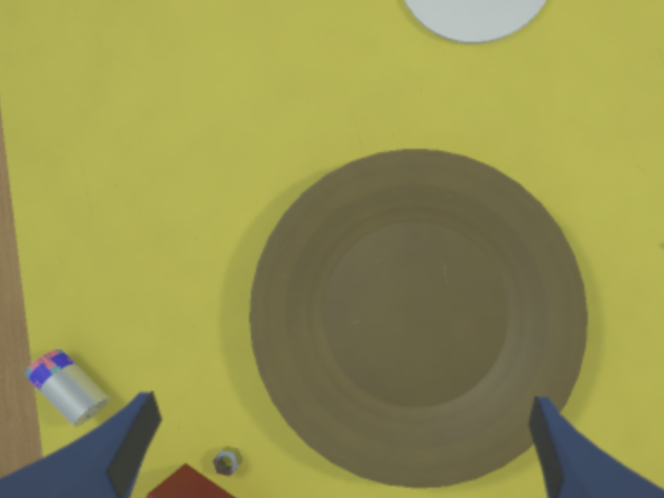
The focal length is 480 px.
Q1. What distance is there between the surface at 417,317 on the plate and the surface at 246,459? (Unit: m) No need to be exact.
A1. 0.16

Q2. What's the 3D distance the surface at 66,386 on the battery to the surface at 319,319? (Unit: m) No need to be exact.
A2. 0.18

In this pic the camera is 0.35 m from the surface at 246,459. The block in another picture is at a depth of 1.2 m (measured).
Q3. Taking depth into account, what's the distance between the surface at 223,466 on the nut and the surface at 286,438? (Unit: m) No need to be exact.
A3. 0.05

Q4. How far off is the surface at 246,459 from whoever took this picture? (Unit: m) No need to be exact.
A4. 0.35

